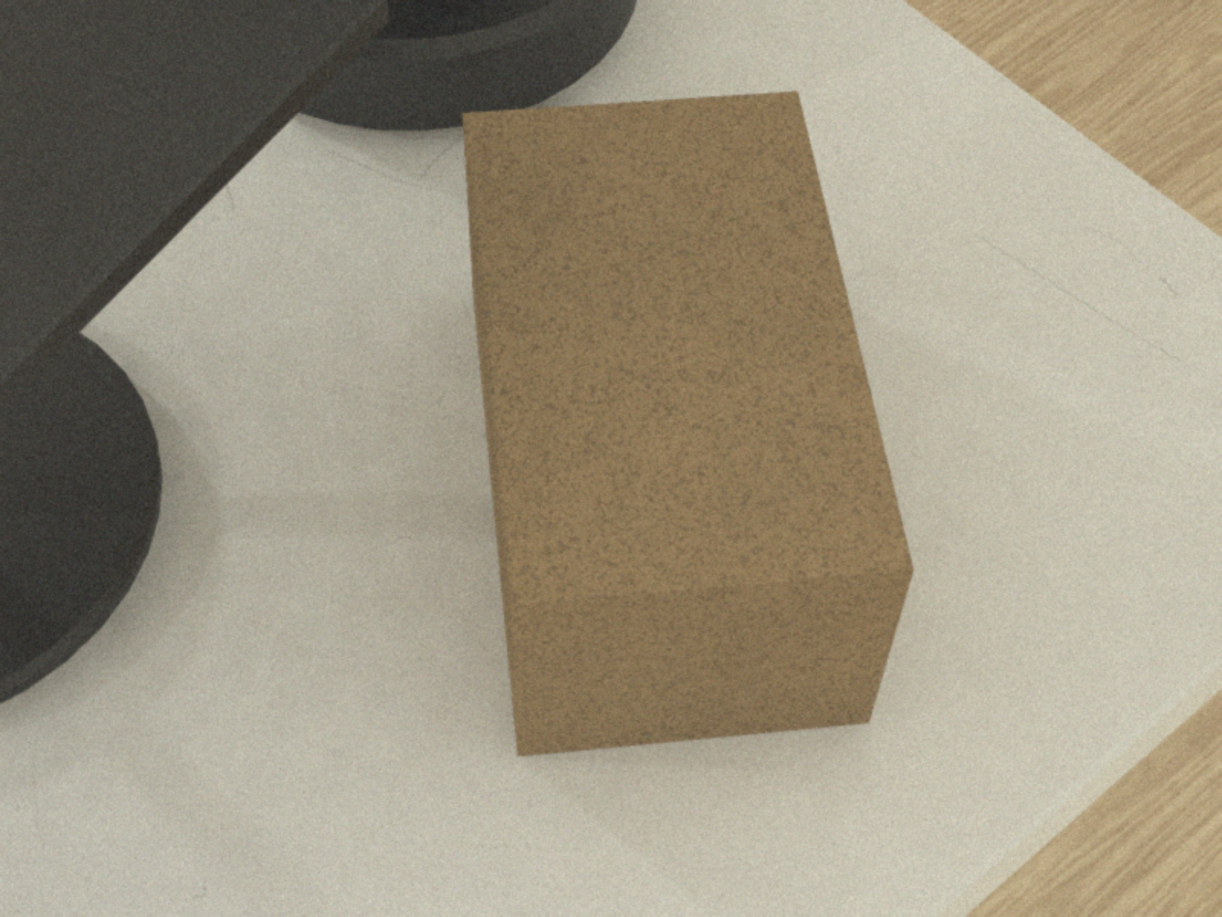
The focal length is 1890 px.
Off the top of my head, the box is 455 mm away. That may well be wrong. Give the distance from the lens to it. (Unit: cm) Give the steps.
Real size: about 8.3 cm
Opposite edges: (486, 435), (871, 398)
Size in pixels = sqrt((871 - 486)^2 + (435 - 398)^2) = 387 px
Distance from the camera = focal length * real size / size in pixels = 1890 * 8.3 / 387 = 40.5 cm
